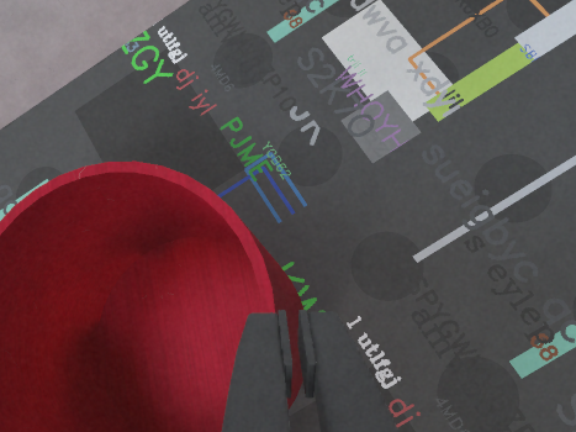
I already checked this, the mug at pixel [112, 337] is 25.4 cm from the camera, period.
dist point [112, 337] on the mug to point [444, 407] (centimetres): 14.4
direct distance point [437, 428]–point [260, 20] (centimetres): 20.4
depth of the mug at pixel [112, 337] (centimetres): 25.4
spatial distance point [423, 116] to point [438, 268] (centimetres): 6.9
